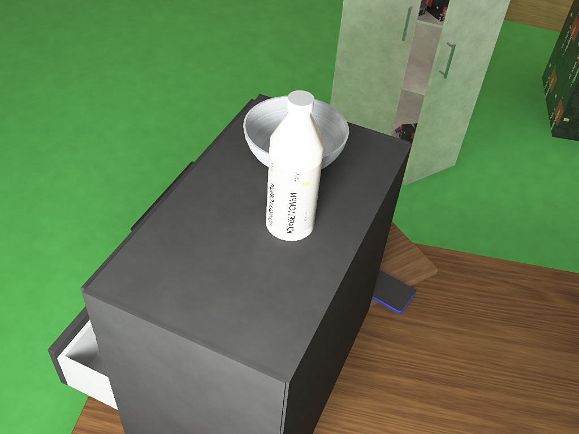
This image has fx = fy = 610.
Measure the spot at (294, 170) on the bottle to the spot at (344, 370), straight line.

59.4 cm.

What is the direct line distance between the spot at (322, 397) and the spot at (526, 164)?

199 cm.

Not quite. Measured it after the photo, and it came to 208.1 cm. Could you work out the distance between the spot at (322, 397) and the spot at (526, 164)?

208.1 cm.

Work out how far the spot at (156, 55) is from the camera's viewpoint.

324.6 cm.

